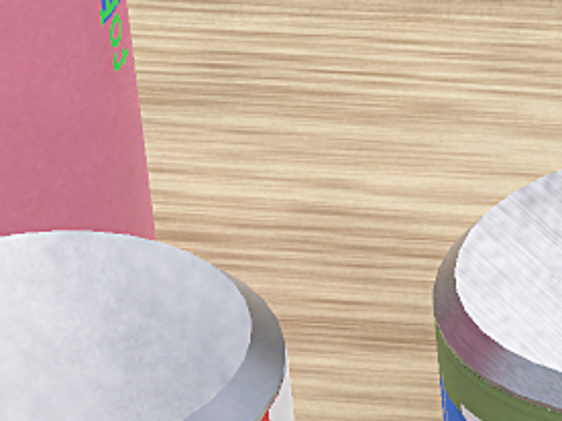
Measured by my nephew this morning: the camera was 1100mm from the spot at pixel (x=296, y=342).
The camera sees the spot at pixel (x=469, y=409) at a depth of 1016mm.
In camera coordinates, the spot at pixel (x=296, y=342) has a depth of 1100mm.
